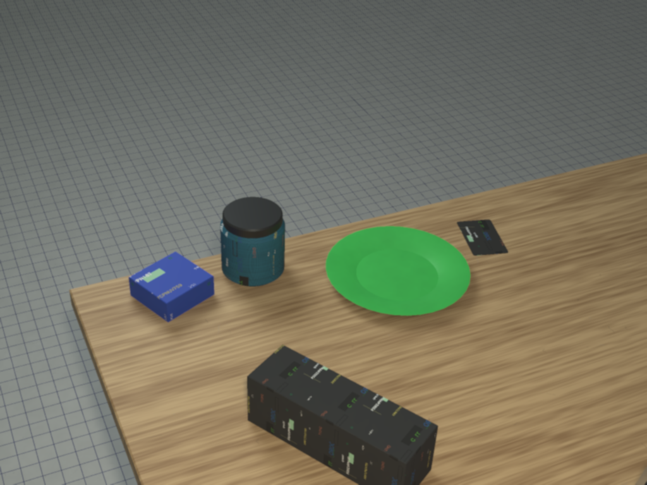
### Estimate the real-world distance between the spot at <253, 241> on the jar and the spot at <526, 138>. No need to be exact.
241 centimetres

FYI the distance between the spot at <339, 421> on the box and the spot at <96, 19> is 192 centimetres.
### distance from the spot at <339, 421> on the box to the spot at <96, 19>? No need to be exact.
192 centimetres

